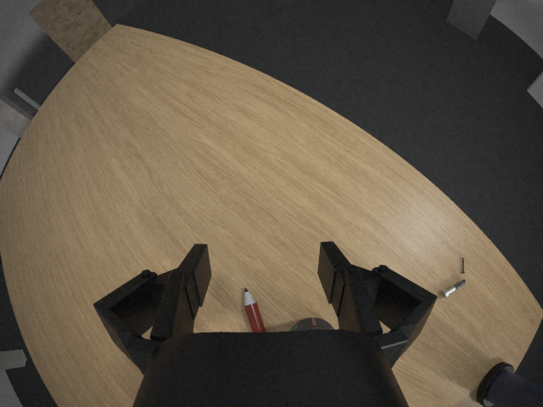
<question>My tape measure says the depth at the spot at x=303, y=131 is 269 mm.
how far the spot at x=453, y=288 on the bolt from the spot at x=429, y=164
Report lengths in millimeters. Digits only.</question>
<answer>801</answer>
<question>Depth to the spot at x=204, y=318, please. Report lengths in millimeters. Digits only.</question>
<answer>227</answer>
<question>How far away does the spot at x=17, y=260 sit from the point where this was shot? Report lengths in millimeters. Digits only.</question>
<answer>306</answer>
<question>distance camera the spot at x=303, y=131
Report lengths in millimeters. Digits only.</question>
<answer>269</answer>
